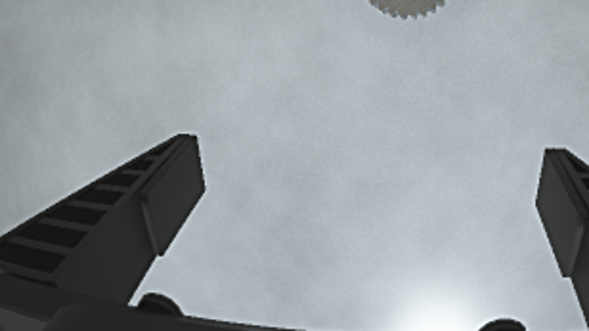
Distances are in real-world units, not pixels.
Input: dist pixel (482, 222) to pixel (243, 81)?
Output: 12.4 centimeters
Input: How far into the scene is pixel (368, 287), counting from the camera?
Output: 22.7 centimeters
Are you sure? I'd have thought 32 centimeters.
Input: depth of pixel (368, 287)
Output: 22.7 centimeters
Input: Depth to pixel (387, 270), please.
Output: 22.3 centimeters
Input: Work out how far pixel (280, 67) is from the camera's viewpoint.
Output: 21.7 centimeters
